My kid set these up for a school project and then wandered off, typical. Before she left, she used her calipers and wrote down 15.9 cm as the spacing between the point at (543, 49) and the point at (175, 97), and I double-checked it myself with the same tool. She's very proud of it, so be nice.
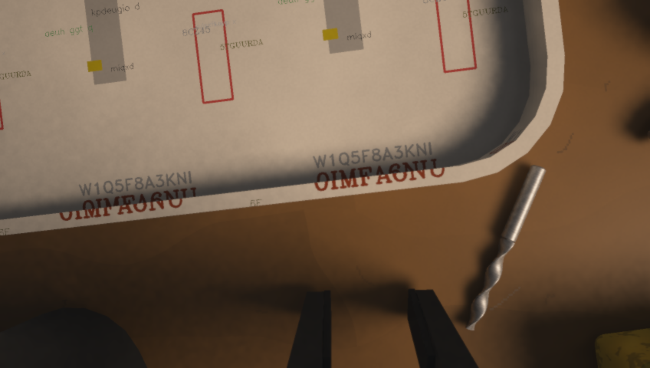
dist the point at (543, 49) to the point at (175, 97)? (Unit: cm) Using the given value, 15.9 cm.
